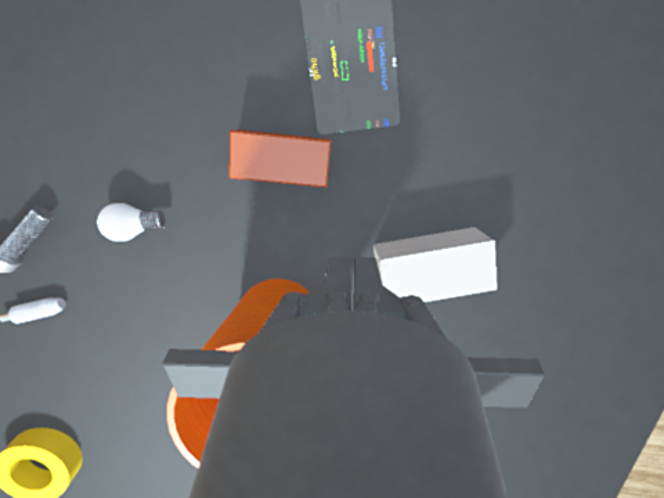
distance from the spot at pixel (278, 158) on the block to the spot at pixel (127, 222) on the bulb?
10.4 centimeters

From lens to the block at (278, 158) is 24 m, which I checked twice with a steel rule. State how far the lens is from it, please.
It looks closer to 23.5 centimeters, so I'd double-check that 24 m.

